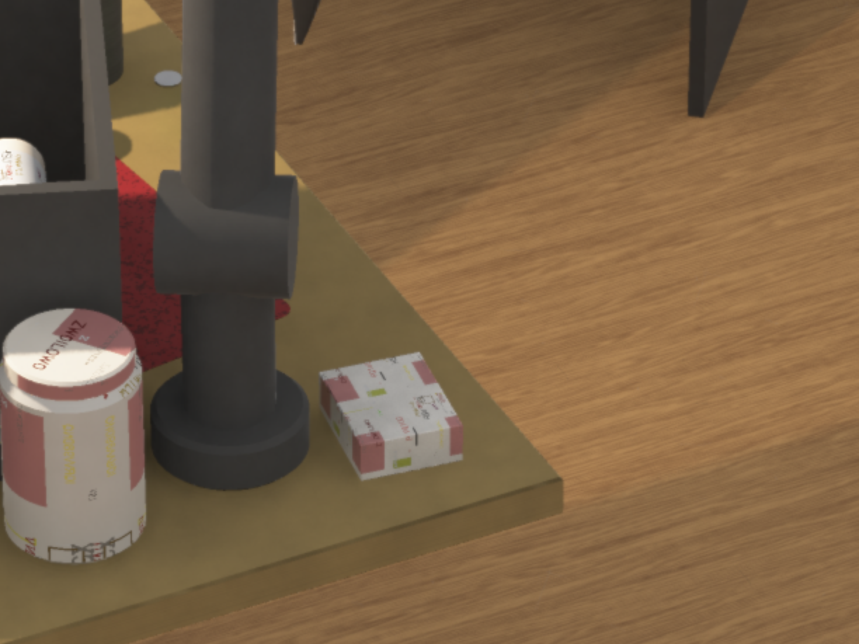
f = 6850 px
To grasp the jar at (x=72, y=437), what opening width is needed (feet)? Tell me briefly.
Around 0.3 feet, I'd say.

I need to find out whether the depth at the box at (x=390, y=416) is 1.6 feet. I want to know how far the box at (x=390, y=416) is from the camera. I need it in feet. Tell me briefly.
Somewhere near 14.3 feet.

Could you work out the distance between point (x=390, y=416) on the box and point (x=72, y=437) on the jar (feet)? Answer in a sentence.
I get 0.8 feet.

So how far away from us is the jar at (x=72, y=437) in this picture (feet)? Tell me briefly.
About 13.9 feet.

